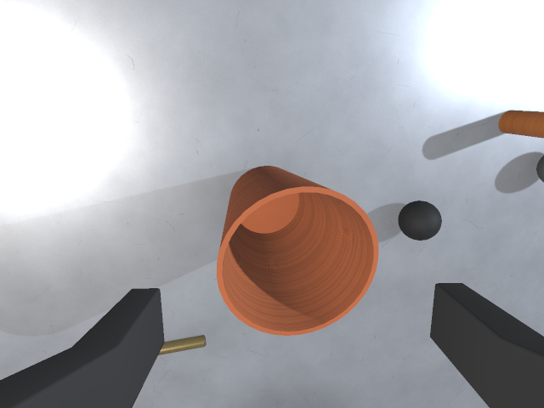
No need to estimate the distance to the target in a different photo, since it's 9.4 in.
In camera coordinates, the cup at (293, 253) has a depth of 10 in.
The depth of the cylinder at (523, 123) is 10.8 in.
